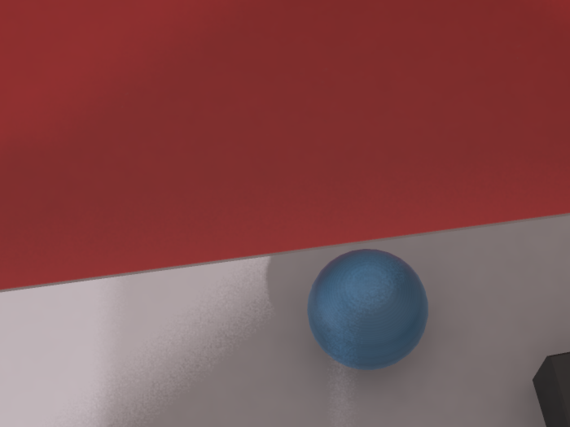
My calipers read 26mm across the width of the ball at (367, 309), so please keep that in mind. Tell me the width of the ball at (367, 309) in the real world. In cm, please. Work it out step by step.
True size ≈ 2.6 cm (given)
So the width is 2.6 cm.
